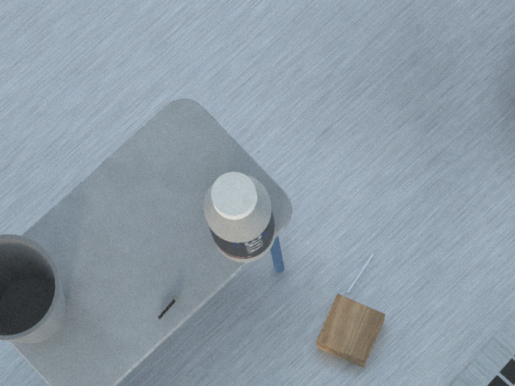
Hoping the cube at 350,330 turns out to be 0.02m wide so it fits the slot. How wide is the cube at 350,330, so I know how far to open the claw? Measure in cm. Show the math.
Depth ≈ 146.6 cm
Edges: (325, 319), (375, 341)
Size in pixels = sqrt((375 - 325)^2 + (341 - 319)^2) = 55 px
Focal length ≈ 1780 px
Actual size = depth * size in pixels / focal length = 146.6 * 55 / 1780 = 4.5 cm
